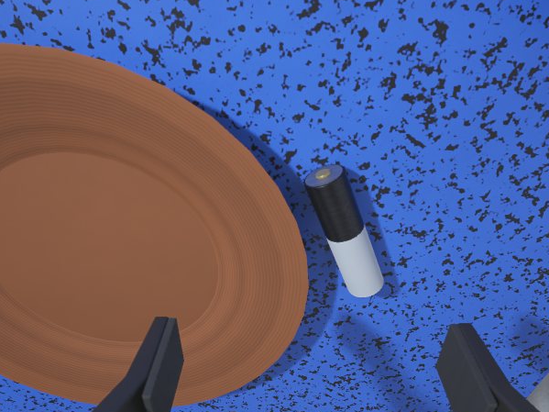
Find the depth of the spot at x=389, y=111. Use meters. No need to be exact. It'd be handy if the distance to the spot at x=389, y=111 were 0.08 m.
0.15
